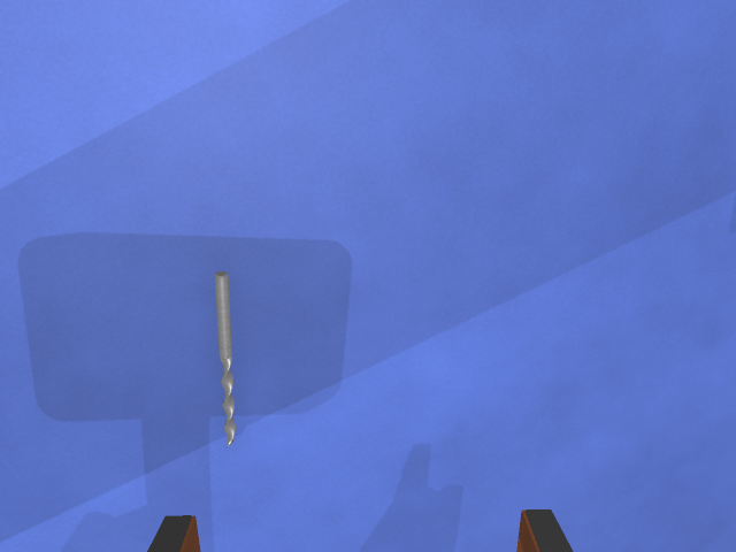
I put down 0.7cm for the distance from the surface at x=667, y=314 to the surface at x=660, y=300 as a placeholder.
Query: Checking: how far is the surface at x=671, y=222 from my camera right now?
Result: 18.6cm, roughly.
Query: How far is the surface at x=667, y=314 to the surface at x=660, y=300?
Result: Roughly 0.8cm in a straight line.
